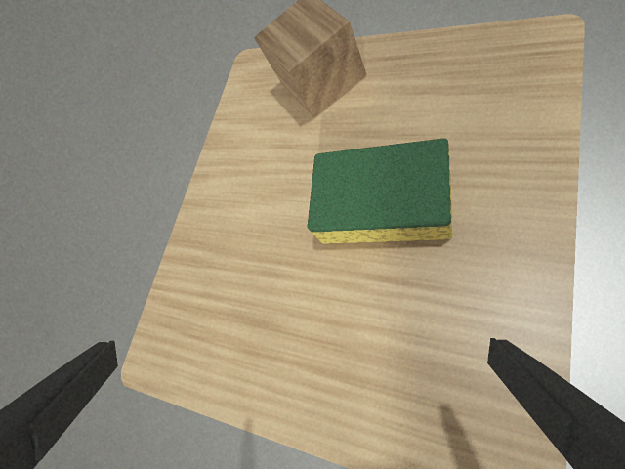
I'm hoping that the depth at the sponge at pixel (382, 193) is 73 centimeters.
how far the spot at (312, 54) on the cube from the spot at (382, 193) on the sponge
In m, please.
about 0.113 metres
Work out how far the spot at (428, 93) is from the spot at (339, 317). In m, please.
about 0.174 metres
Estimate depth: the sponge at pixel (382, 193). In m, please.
about 0.237 metres
